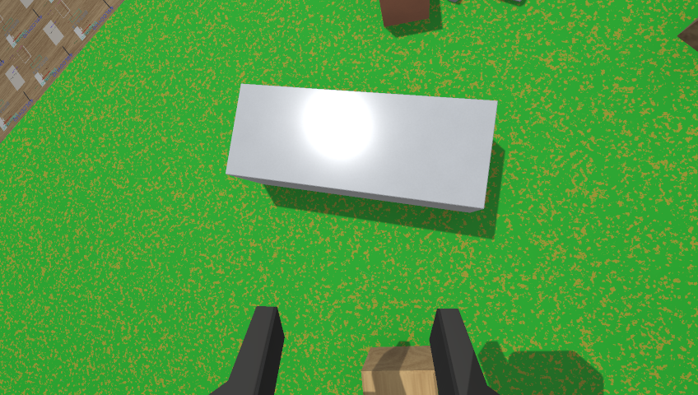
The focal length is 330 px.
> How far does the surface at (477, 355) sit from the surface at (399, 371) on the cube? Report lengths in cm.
6.1
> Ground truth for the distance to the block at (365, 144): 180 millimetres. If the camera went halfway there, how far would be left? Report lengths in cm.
9
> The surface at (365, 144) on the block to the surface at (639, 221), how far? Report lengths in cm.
16.6
